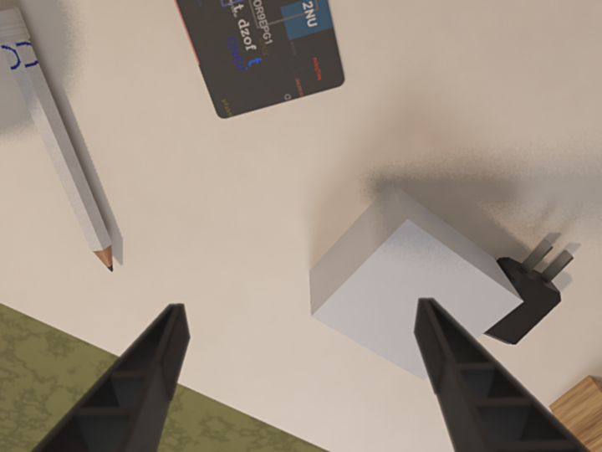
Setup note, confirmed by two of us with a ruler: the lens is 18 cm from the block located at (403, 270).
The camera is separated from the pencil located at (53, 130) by 17 cm.
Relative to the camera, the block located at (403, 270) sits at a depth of 18 cm.
